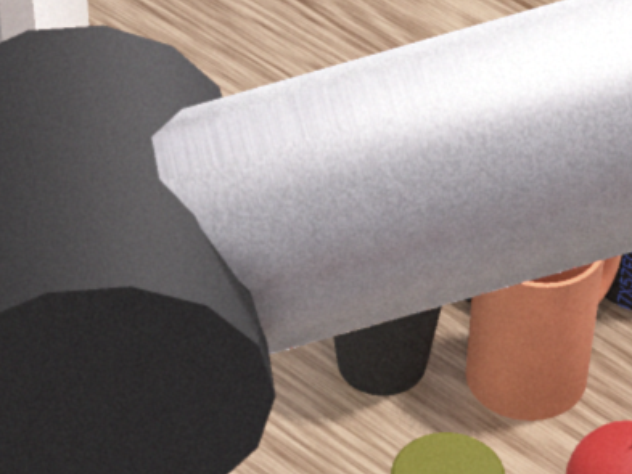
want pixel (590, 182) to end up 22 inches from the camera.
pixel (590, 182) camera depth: 24 inches
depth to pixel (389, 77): 24.4 inches
